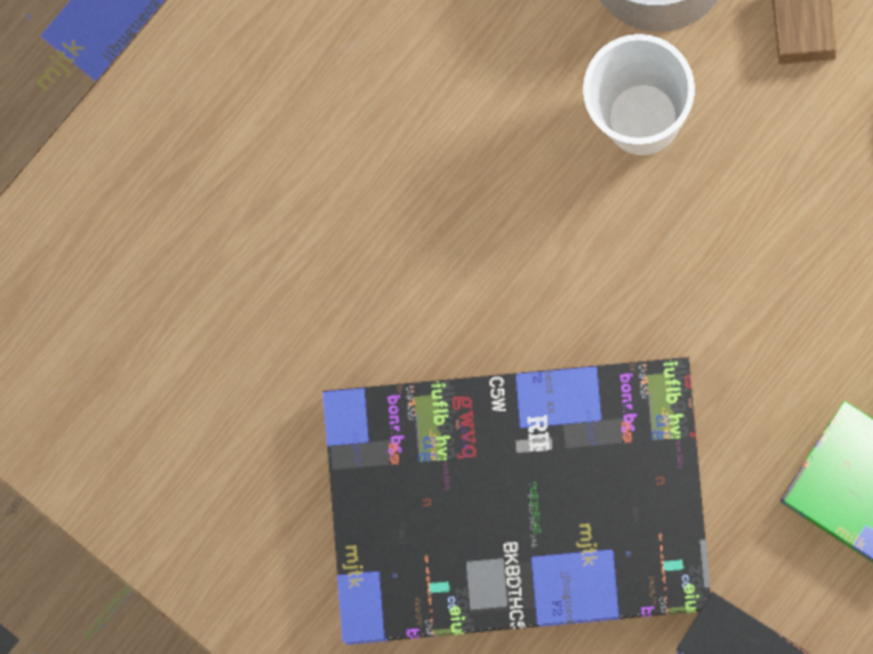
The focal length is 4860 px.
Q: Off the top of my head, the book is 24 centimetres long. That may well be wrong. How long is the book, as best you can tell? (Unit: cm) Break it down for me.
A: Distance ≈ 301.4 cm
Opposite edges: (334, 517), (700, 483)
Size in the image = √((700 - 334)² + (517 - 483)²) = 368 px
True size = distance · size in the image / focal length = 301.4 · 368 / 4860 = 22.8 cm
